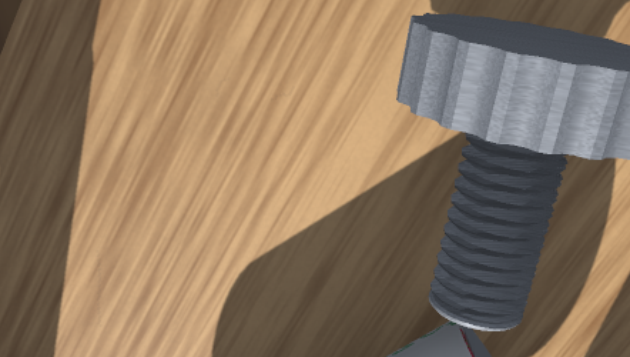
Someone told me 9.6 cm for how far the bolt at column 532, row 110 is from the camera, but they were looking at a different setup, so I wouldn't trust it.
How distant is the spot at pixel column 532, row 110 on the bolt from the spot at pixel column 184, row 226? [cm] 6.9 cm
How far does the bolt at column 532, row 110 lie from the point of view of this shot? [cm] 9.9 cm
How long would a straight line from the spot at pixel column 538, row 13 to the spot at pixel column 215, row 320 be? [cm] 8 cm
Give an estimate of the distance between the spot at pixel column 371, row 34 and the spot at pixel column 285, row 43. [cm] 1.4 cm
